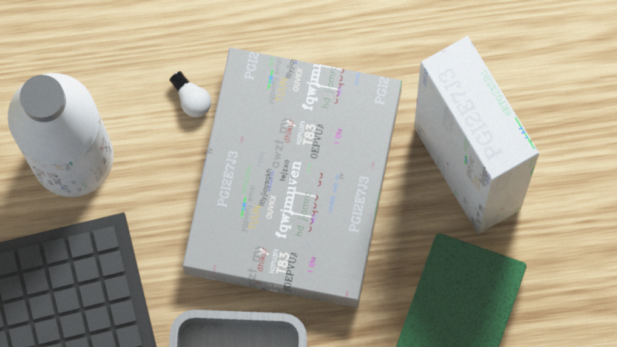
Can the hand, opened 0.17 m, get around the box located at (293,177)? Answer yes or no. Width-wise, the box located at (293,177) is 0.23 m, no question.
No.
